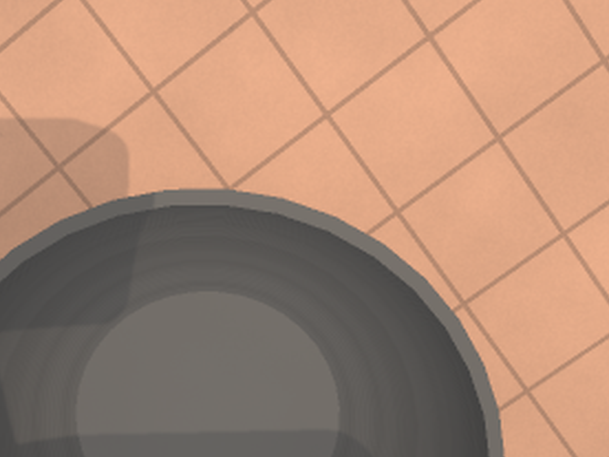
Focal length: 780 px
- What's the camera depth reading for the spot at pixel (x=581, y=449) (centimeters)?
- 19.9 centimeters
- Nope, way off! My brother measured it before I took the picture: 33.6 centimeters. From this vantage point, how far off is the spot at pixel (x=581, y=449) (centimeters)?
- 33.6 centimeters
